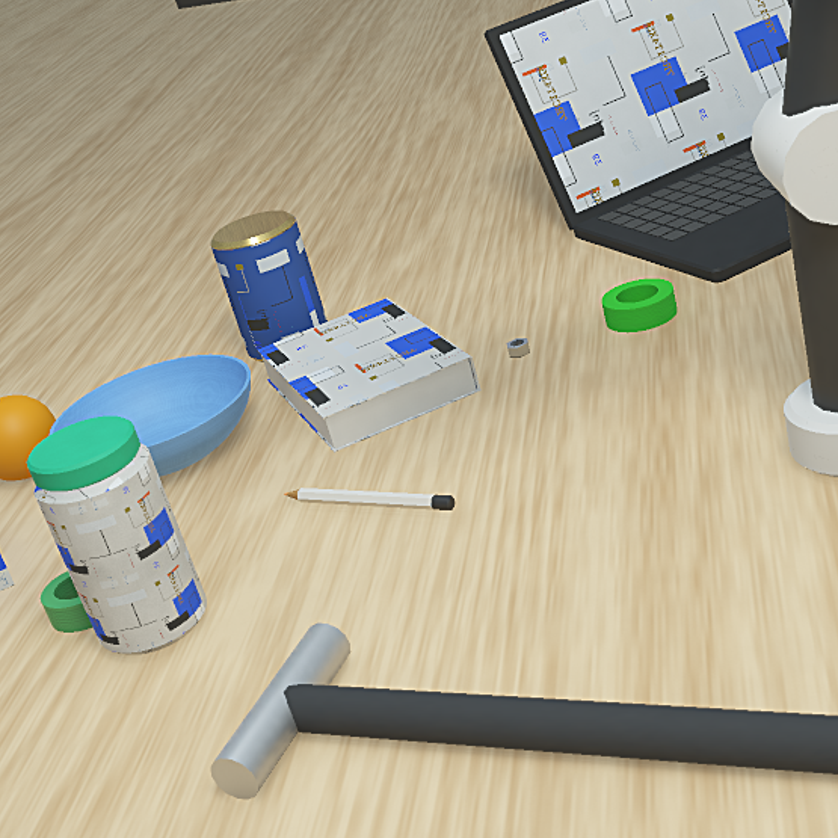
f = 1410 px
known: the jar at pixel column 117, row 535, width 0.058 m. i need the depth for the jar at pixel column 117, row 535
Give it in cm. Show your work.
Real span = 5.8 cm (from the question)
Endpoints: (63, 558), (172, 514)
Span in pixels = sqrt((172 - 63)^2 + (558 - 514)^2) = 118 px
Distance from the camera = focal length * real span / span in pixels = 1410 * 5.8 / 118 = 69.3 cm
